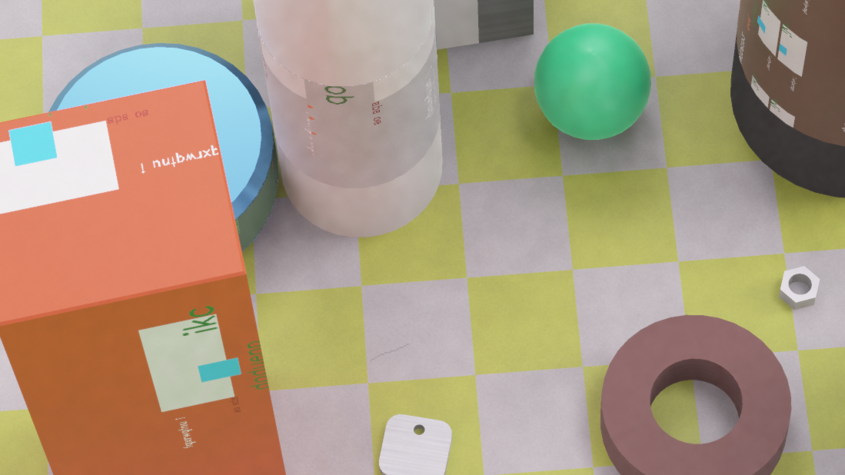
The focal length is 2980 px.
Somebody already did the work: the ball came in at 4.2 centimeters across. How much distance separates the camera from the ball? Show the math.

True size = 4.2 cm, as given
Opposite edges: (534, 81), (650, 81)
Size in the image = 650 - 534 = 116 px
Distance from the camera = focal length · true size / size in the image = 2980 · 4.2 / 116 = 107.9 cm
